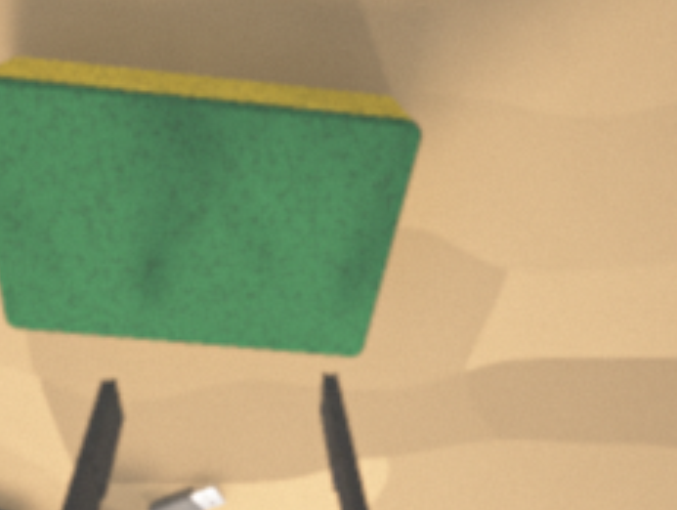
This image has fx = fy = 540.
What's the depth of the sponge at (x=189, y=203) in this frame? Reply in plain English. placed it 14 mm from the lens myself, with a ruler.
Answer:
That 14 mm doesn't fit this picture. I'd estimate 14.3 centimeters.
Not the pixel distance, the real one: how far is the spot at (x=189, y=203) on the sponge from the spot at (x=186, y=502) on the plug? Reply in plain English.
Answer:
About 15.9 centimeters.
